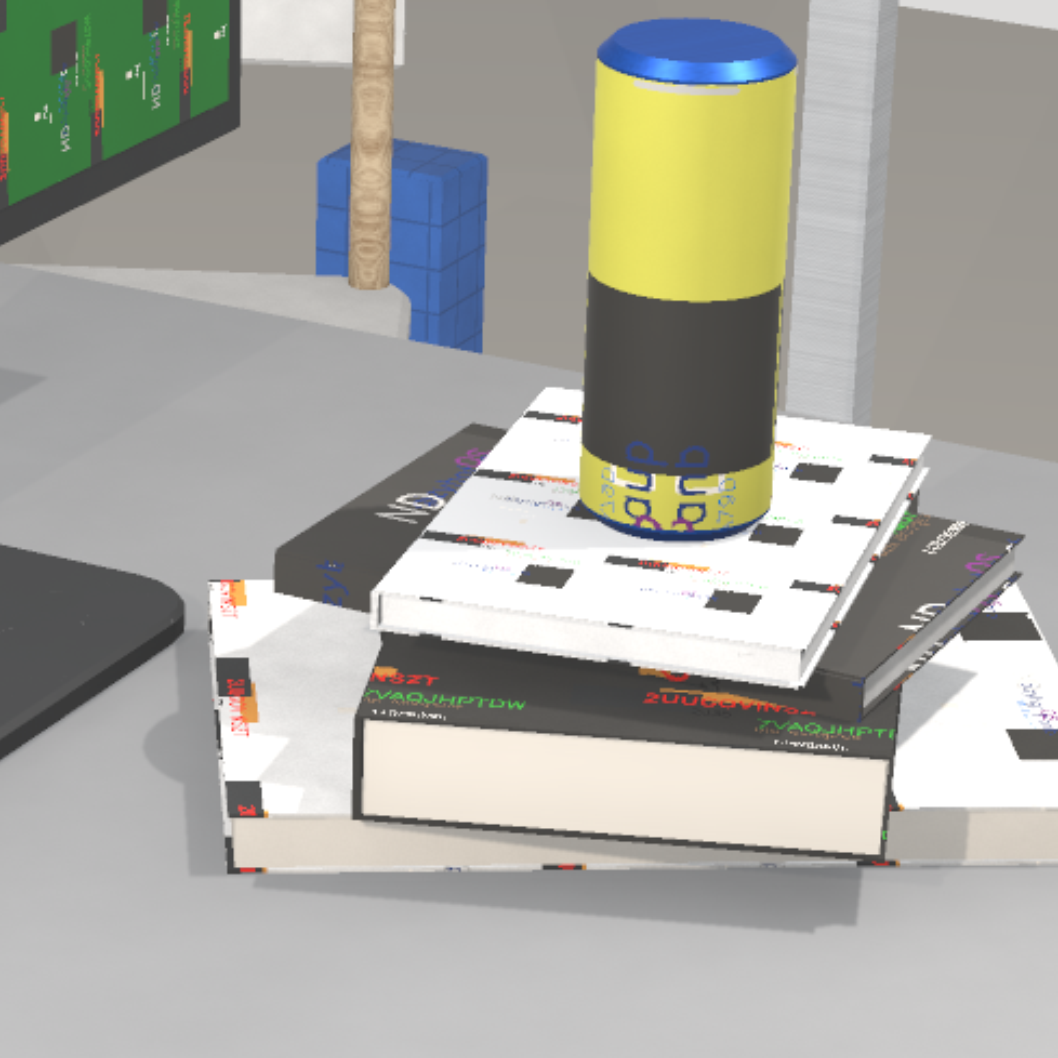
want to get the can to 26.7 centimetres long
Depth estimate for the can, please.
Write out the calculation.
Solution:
Physical size ≈ 14.0 cm
Opposite edges: (670, 542), (699, 19)
Size in pixels = √((699 − 670)² + (542 − 19)²) = 524 px
Focal length ≈ 4540 px
Depth = focal length × physical size / size in pixels = 4540 × 14.0 / 524 = 121.3 cm
